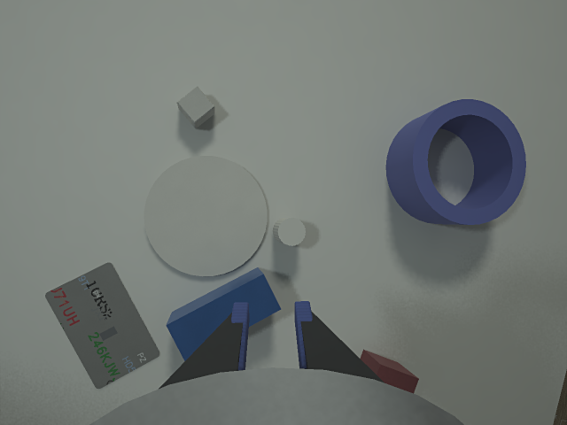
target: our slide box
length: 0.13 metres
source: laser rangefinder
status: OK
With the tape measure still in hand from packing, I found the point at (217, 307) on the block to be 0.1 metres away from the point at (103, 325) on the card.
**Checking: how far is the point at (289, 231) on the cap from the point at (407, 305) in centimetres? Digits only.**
13.9

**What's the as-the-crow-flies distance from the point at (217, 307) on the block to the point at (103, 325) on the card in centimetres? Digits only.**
10

